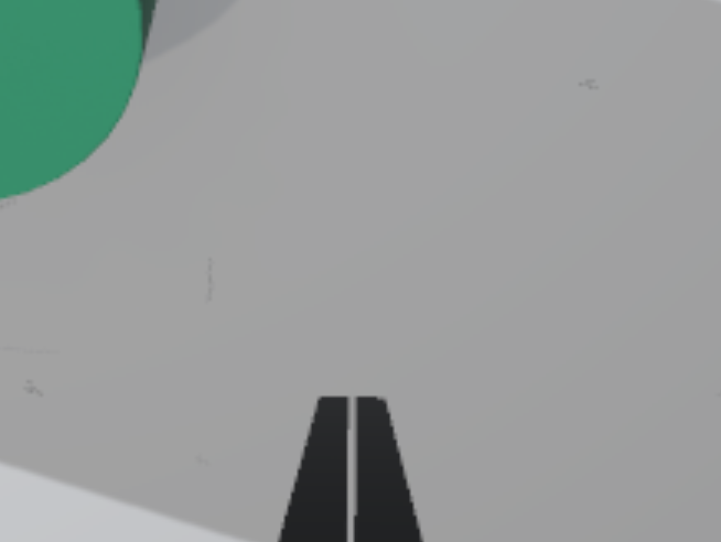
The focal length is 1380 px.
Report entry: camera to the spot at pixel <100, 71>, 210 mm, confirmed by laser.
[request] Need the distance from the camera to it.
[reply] 210 mm
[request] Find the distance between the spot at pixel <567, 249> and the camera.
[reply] Approximately 266 mm
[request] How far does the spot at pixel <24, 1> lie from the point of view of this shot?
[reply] Approximately 203 mm
